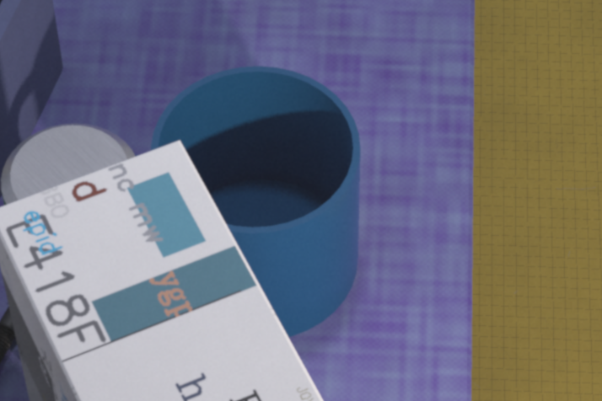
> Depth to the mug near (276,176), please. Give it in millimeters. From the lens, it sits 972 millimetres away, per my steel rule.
The camera is 972 millimetres from the mug near (276,176).
